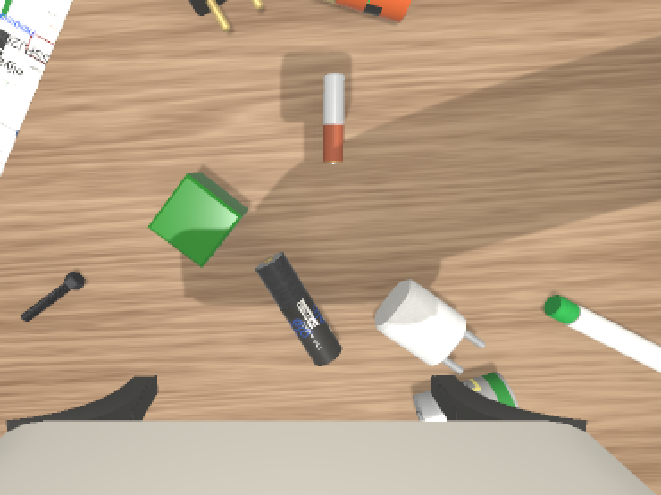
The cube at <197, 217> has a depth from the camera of 0.177 metres.
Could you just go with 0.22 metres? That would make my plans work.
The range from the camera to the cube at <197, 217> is 0.177 metres.
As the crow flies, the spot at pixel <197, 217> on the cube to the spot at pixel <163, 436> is 0.121 metres.
